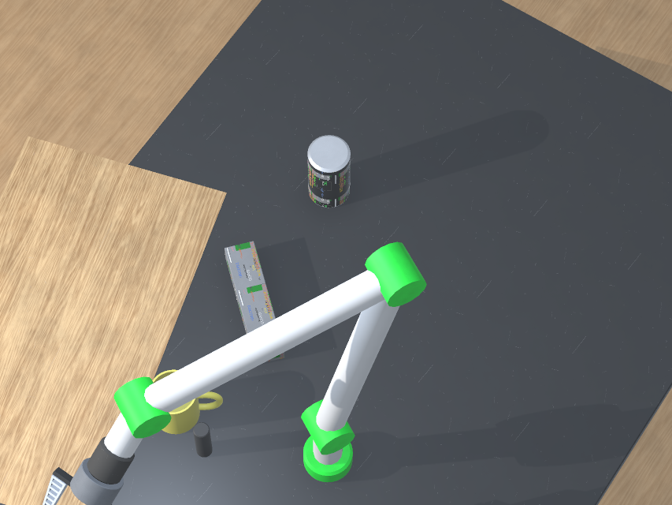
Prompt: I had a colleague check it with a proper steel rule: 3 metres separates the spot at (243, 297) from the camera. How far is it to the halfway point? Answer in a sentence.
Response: That comes to 1.5 metres.

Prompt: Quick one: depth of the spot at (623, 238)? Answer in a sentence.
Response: The depth is 3.09 metres.

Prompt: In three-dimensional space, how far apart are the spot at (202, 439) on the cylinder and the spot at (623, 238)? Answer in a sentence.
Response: I get 0.74 metres.

